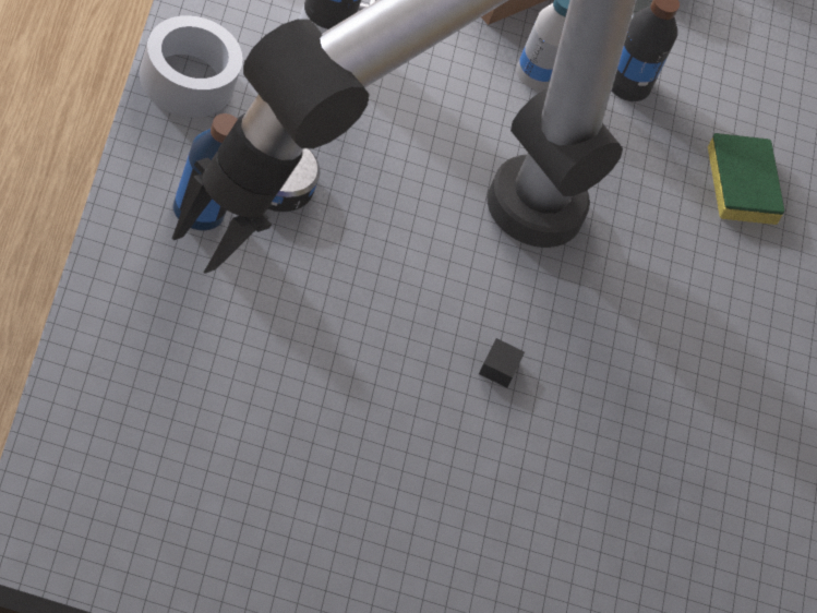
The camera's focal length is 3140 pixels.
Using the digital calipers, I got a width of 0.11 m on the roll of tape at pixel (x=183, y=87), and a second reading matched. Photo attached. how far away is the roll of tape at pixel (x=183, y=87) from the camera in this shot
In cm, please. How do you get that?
Actual size ~ 11.0 cm (your figure)
Opposite edges: (145, 51), (236, 82)
Apparent size = sqrt((236 - 145)**2 + (82 - 51)**2) = 96 px
Depth = focal length * actual size / apparent size = 3140 * 11.0 / 96 = 359.8 cm
